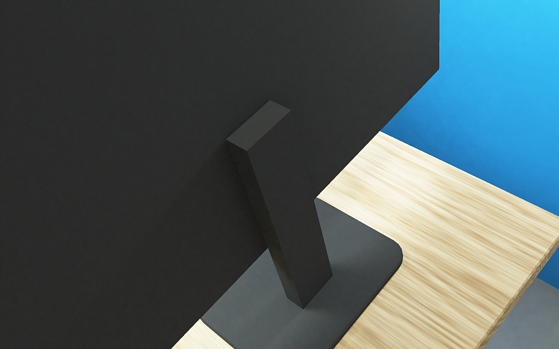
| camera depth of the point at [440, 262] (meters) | 0.676 |
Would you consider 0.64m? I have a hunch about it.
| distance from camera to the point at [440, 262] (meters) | 0.676 |
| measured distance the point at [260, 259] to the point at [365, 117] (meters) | 0.223 |
